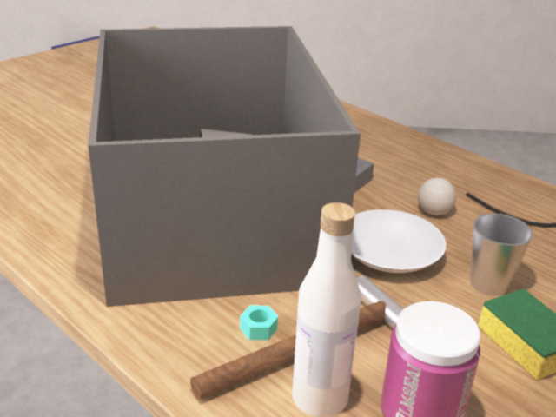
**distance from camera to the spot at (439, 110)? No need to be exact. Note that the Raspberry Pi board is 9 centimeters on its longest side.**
341 centimeters

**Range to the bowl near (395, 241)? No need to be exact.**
100 centimeters

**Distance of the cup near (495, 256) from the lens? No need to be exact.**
87 centimeters

